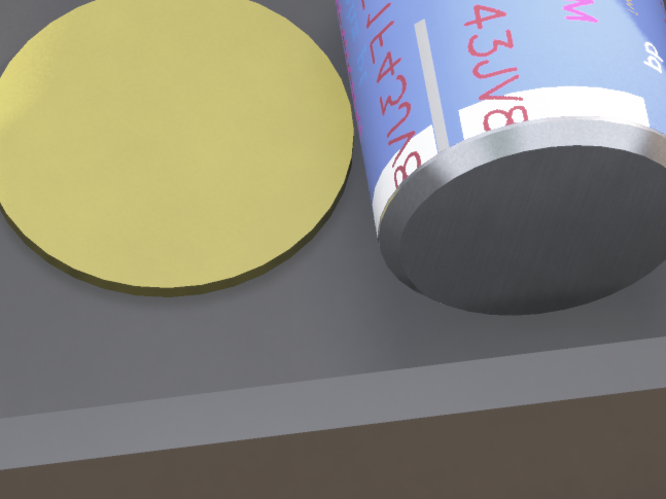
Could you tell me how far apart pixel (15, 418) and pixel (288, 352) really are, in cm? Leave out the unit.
11.1
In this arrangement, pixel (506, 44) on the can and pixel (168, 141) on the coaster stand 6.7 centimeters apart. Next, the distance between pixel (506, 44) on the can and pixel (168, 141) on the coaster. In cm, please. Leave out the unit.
6.7
